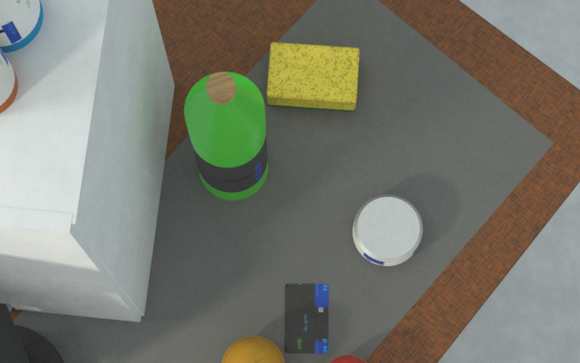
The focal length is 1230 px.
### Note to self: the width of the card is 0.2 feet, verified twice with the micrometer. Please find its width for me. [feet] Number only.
0.2

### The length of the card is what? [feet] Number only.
0.3

